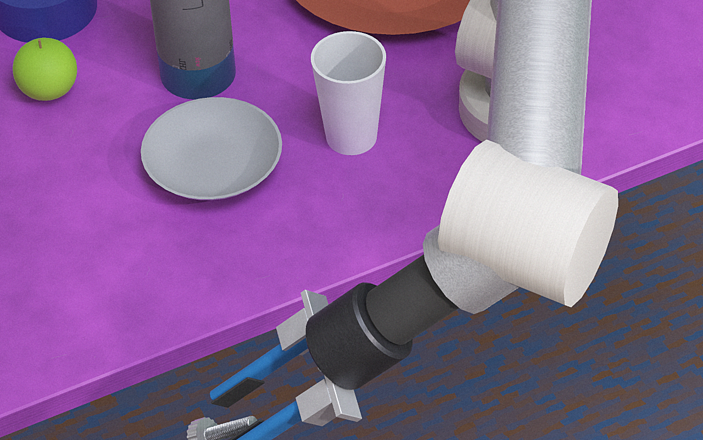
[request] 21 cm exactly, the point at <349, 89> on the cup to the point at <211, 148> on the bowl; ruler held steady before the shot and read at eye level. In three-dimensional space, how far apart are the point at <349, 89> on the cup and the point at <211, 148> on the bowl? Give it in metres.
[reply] 0.21 m
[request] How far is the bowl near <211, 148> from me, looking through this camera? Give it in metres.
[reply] 2.41 m
